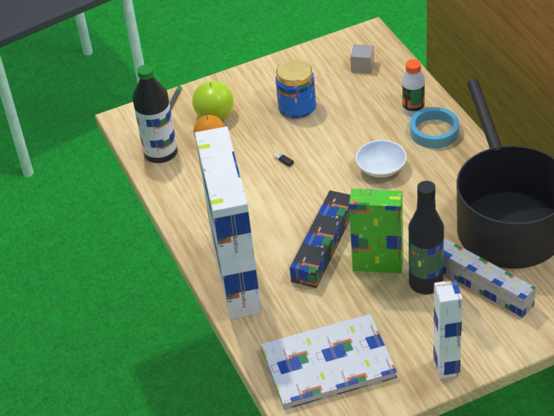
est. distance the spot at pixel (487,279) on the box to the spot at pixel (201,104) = 0.71 meters
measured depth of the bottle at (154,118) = 2.48 meters
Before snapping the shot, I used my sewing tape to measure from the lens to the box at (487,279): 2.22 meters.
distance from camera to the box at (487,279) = 2.22 meters
